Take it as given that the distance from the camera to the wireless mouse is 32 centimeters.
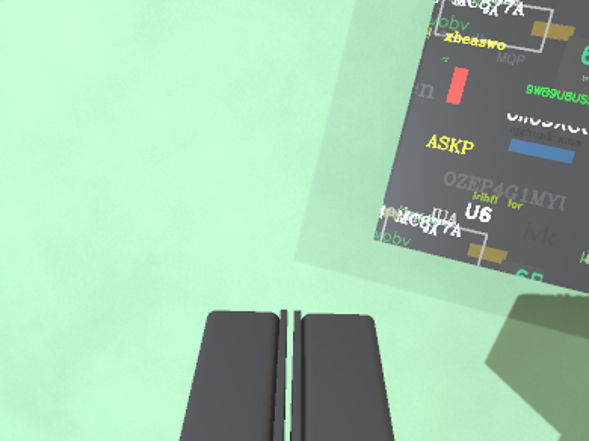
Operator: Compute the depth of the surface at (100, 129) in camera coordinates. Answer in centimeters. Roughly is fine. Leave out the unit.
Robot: 22
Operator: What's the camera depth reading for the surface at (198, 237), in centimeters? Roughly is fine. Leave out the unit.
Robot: 21
